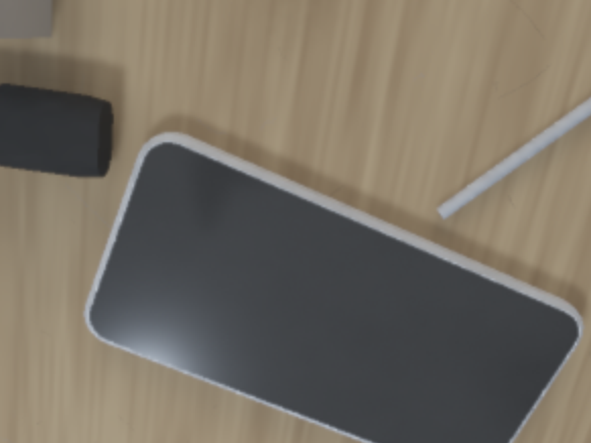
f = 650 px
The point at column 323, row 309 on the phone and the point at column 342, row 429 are 4.4 cm apart.
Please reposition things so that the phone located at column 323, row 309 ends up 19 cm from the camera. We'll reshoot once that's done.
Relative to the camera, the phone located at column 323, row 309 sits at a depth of 19.9 cm.
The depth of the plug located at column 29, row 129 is 17.8 cm.
